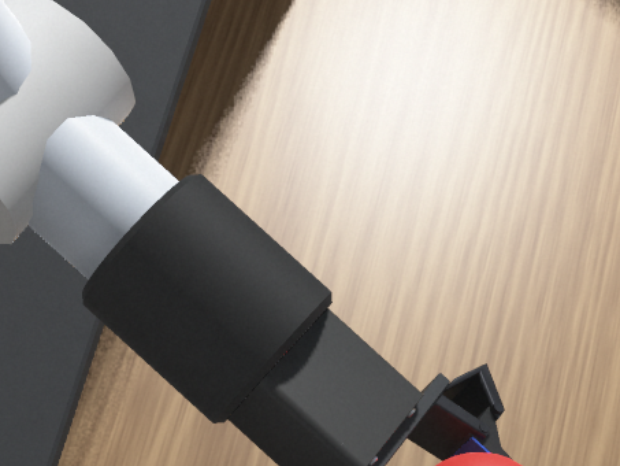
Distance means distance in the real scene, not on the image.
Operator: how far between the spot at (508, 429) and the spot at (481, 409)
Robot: 90.8 cm.
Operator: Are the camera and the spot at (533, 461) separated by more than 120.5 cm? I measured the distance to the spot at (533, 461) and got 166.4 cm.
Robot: Yes.
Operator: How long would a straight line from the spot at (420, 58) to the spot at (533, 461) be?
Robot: 42 cm.
